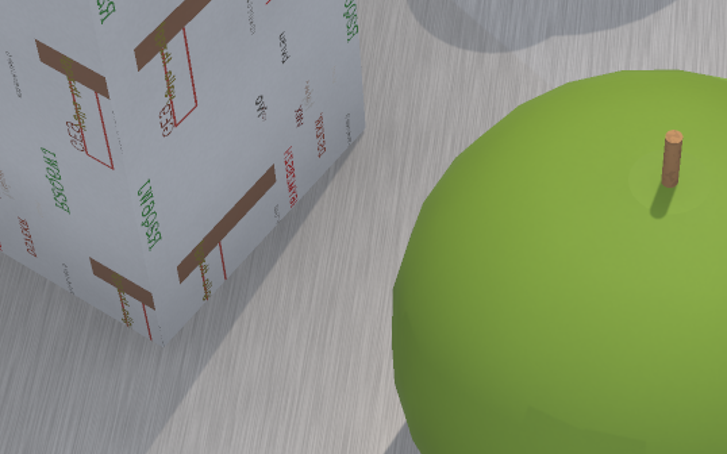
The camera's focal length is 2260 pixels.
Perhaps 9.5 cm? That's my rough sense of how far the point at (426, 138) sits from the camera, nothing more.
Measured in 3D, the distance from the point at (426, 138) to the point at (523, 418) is 11.9 cm.
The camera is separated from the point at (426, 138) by 43.6 cm.
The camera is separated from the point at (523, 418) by 32.6 cm.
